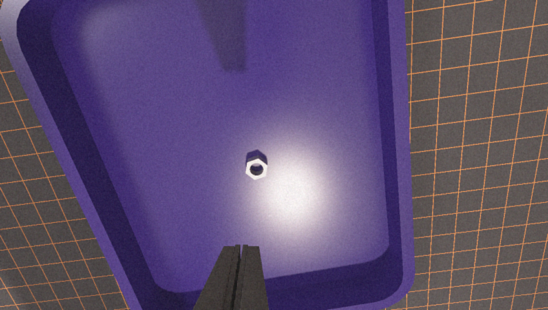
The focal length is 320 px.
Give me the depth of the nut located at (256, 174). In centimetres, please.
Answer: Approximately 20.4 cm.
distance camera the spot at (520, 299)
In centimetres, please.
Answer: It's about 25.7 cm away.
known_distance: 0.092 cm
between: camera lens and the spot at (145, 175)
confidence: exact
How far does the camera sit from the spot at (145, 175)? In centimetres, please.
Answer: That 0.092 cm doesn't fit this picture. I'd estimate 20.8 cm.
